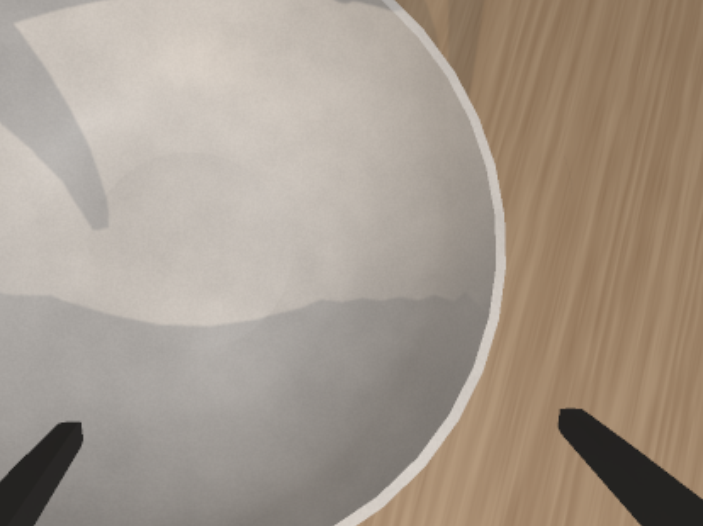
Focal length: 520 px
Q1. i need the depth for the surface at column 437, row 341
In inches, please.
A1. Approx. 6.1 inches.

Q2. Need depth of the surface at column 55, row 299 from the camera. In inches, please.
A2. Approx. 5.9 inches.

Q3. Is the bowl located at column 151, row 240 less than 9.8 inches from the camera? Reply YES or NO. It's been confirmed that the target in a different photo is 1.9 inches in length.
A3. YES.

